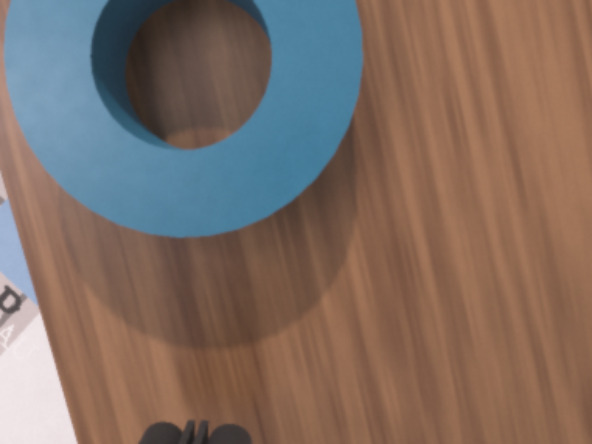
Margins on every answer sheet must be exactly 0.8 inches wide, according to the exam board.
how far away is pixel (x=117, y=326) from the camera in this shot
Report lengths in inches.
4.7 inches
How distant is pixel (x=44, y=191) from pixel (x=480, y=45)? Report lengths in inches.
3.8 inches
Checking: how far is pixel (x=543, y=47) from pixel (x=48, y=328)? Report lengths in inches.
4.7 inches
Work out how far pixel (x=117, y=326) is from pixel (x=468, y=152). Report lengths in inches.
3.3 inches
